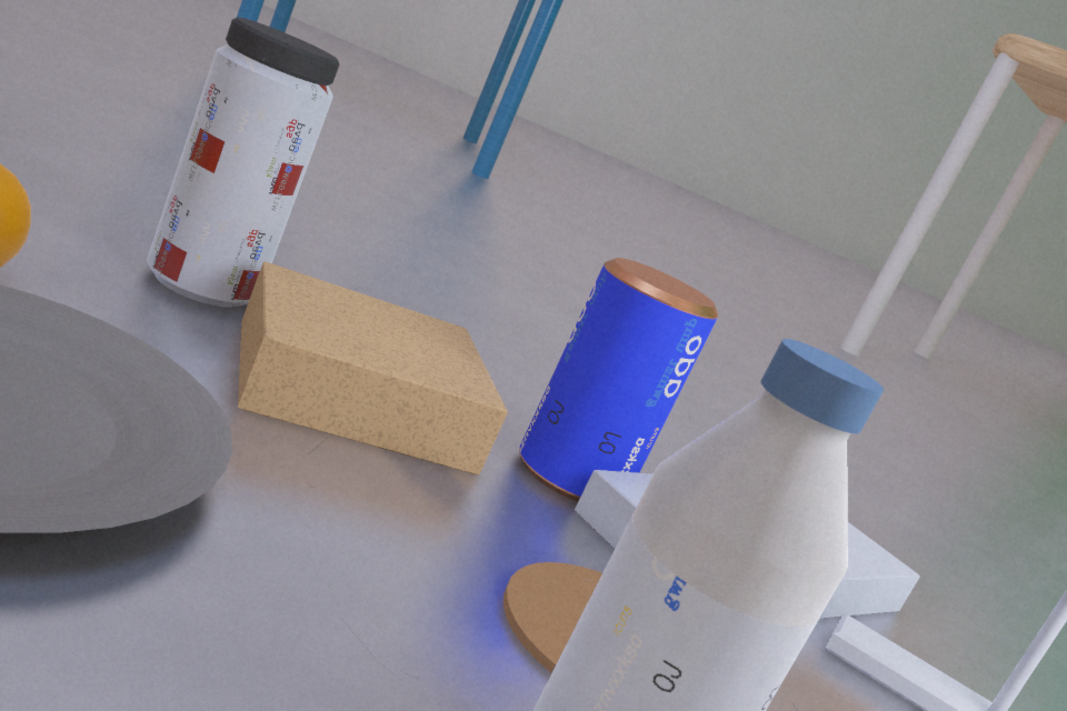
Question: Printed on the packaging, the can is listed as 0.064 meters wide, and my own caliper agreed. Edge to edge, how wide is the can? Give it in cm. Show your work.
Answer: Real size ~ 6.4 cm (from the question)
There's nothing to calculate: the width is 6.4 cm.
